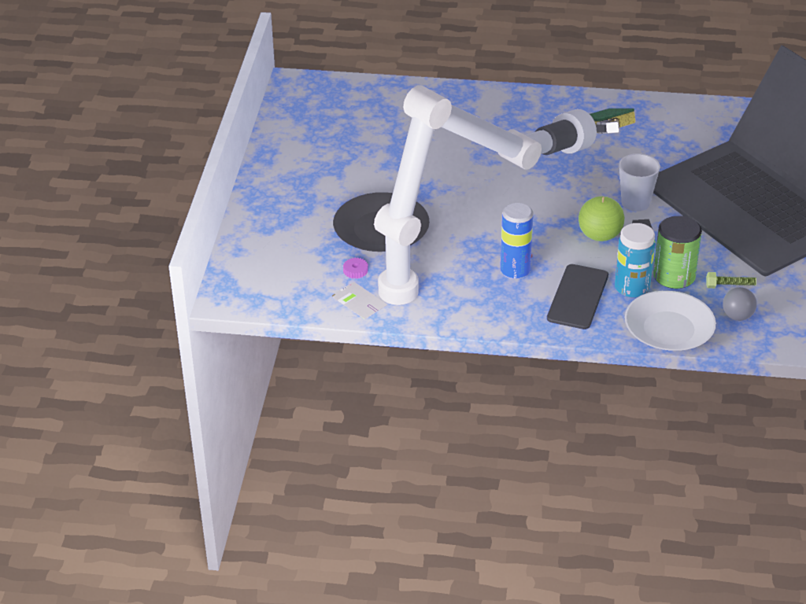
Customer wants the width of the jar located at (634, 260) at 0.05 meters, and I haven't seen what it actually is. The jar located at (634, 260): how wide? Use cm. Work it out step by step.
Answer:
Distance from the camera ≈ 285.8 cm
Endpoints: (617, 258), (653, 262)
Apparent span = √((653 − 617)² + (262 − 258)²) = 36 px
Focal length ≈ 1680 px
Physical span = distance from the camera × apparent span ÷ focal length = 285.8 × 36 ÷ 1680 = 6.1 cm
